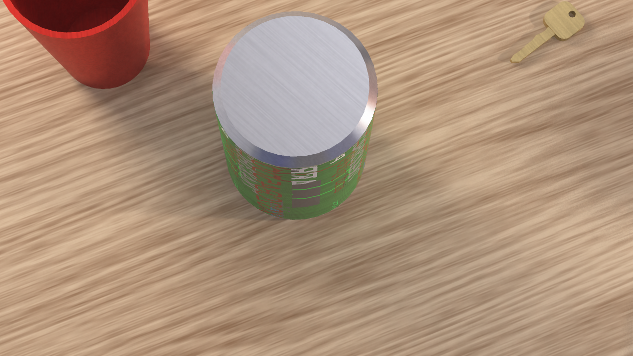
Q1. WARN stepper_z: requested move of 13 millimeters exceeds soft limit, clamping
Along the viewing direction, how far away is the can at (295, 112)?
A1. The depth is 523 millimeters.

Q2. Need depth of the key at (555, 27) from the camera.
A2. About 650 millimeters.

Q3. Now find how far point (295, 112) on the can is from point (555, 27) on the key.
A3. About 196 millimeters.

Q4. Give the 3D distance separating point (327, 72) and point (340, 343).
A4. It's about 154 millimeters.

